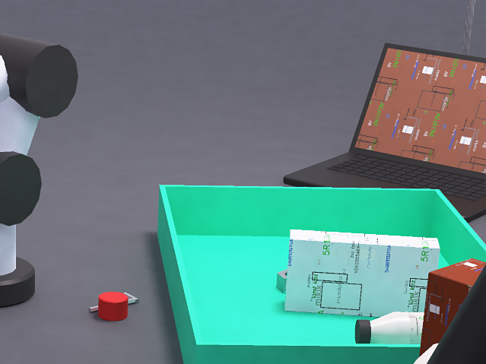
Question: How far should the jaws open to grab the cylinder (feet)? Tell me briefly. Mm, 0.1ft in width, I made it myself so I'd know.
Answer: 0.1ft

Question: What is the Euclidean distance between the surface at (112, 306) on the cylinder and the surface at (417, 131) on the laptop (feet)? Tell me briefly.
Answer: 2.6ft

